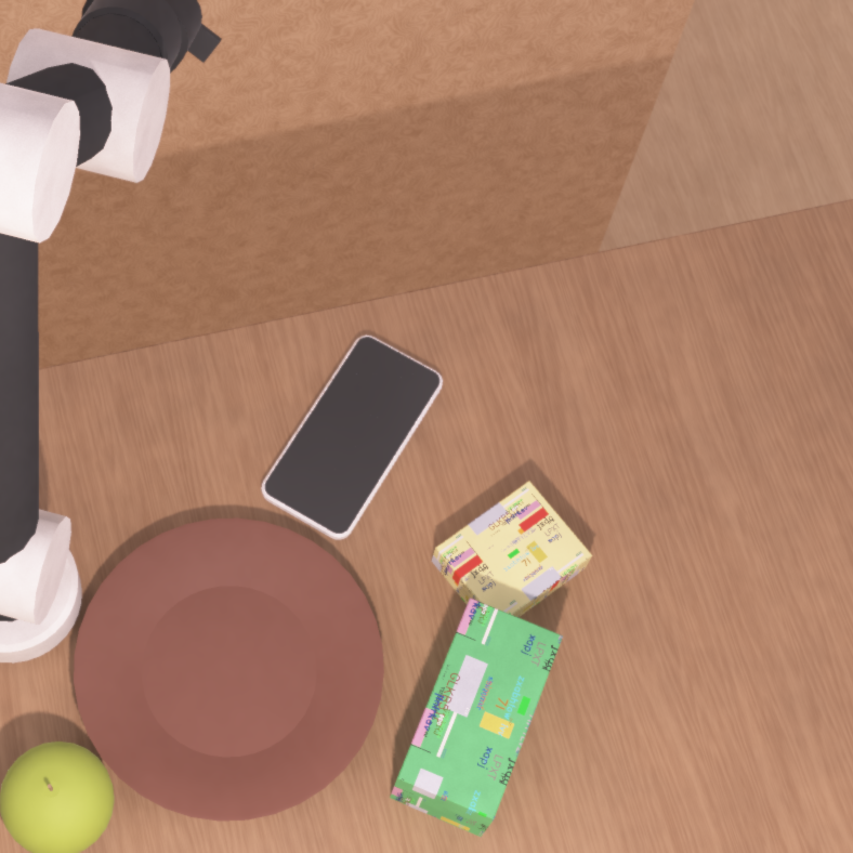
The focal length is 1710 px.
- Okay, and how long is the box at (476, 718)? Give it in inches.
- 5.4 inches
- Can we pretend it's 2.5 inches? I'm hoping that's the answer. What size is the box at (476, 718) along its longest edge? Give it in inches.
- 5.4 inches
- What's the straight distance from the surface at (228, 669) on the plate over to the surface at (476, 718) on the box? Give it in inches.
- 7.1 inches
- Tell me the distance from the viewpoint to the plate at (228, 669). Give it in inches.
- 46.1 inches
